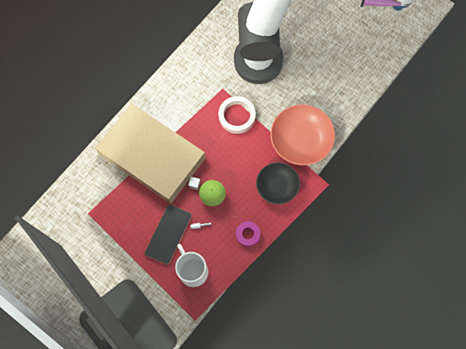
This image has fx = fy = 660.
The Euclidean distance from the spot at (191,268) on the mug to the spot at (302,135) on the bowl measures 48 cm.
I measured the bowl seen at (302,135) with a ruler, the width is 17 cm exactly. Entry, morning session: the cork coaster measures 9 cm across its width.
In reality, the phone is 7 cm wide.
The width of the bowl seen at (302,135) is 17 cm.
